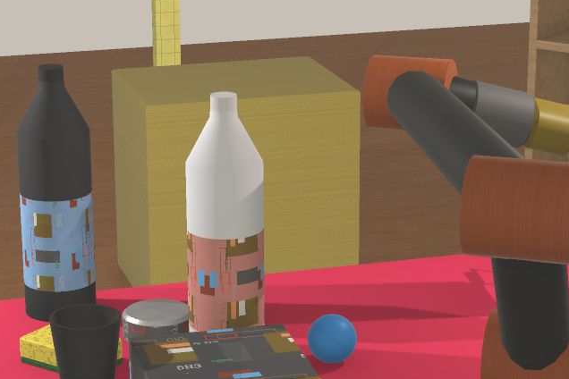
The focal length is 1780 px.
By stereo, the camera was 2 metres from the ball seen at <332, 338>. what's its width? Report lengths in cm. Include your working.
Distance from the camera ~ 200.0 cm (as stated)
Edge pixels: (315, 321), (349, 355)
Apparent size = sqrt((349 - 315)**2 + (355 - 321)**2) = 48 px
Physical size = distance from the camera * apparent size / focal length = 200.0 * 48 / 1780 = 5.4 cm
